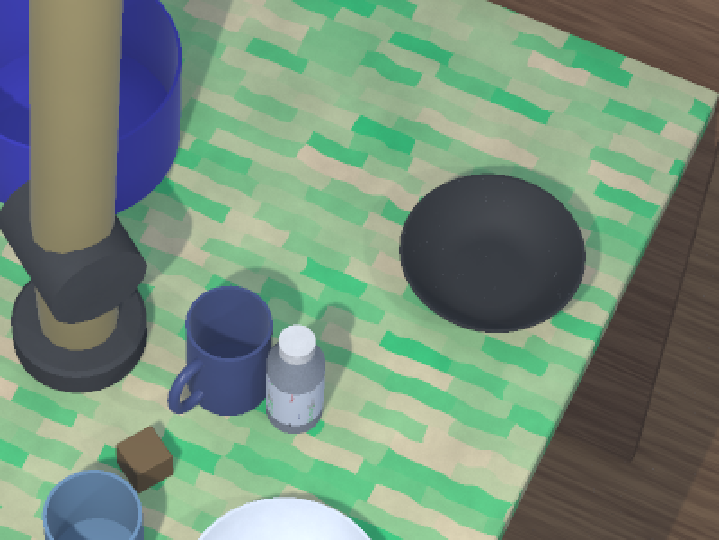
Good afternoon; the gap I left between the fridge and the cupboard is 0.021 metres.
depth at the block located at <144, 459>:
2.2 metres
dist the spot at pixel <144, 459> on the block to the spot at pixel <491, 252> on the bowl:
0.4 metres
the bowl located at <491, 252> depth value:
2.4 metres
